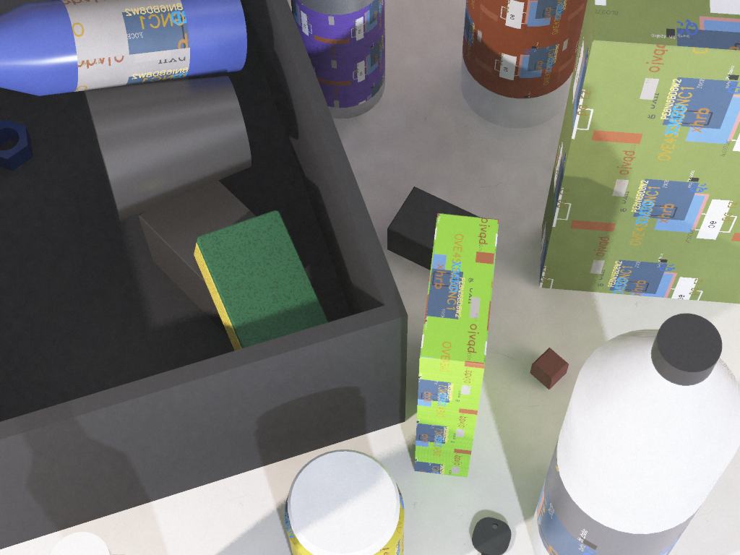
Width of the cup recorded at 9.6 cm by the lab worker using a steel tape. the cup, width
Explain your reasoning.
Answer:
Real size = 9.6 cm, as given
No estimate is needed, so the answer is 9.6 cm.
